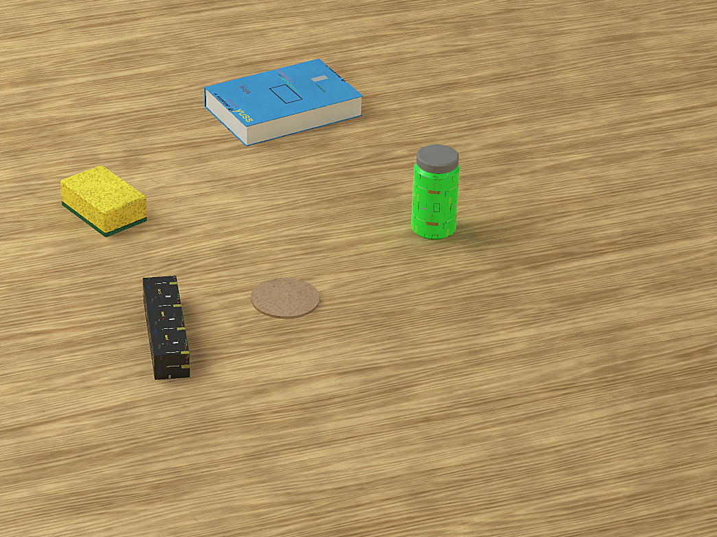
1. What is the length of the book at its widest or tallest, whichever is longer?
0.21 m, roughly.
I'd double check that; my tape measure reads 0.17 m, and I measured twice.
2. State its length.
0.17 m.
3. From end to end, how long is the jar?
0.11 m.
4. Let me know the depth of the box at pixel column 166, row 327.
2.2 m.
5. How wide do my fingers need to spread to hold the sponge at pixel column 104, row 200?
0.07 m
